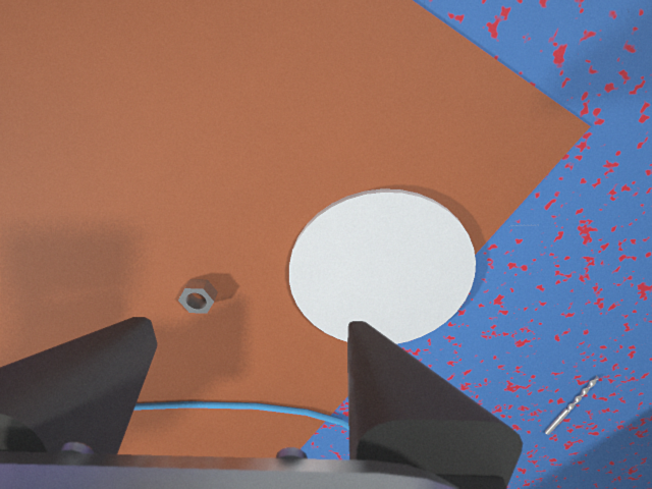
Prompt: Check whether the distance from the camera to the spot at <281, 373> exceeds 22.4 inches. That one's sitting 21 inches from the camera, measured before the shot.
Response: No

